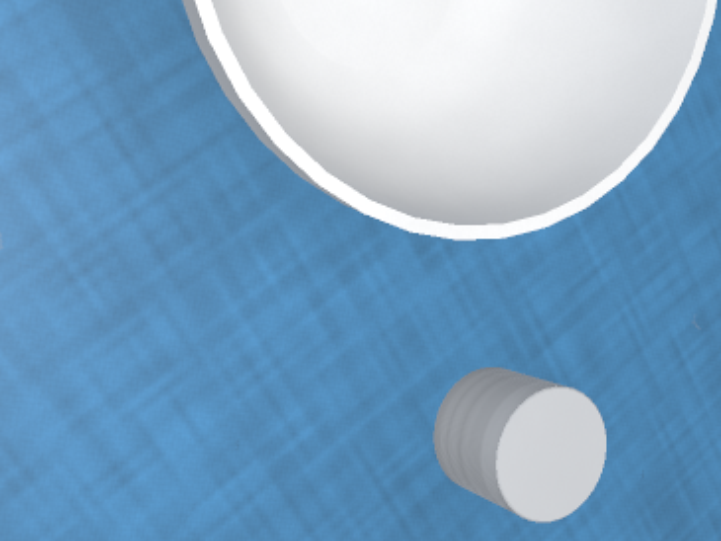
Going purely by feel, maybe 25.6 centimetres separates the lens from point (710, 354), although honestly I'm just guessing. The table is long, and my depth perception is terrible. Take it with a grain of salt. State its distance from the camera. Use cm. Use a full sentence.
The distance from the camera to point (710, 354) is 30.6 centimetres.
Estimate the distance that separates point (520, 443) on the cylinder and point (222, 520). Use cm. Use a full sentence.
A string stretched from point (520, 443) on the cylinder to point (222, 520) would measure 7.7 centimetres.
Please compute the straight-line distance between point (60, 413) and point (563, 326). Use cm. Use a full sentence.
The direct distance between point (60, 413) and point (563, 326) works out to 14.7 centimetres.
